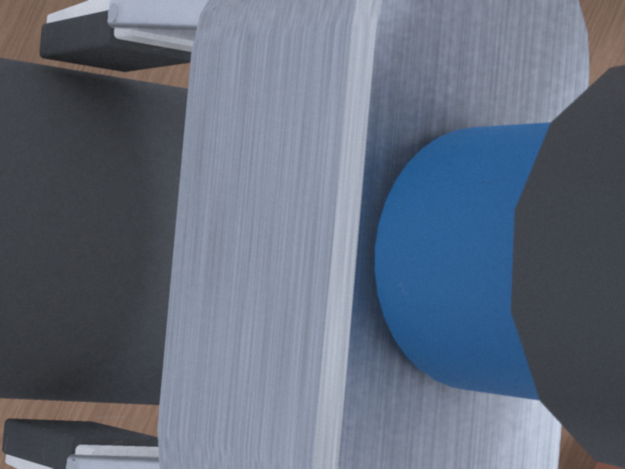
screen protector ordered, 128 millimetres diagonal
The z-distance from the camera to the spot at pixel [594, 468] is 756 millimetres.
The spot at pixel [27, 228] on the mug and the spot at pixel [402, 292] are 145 millimetres apart.
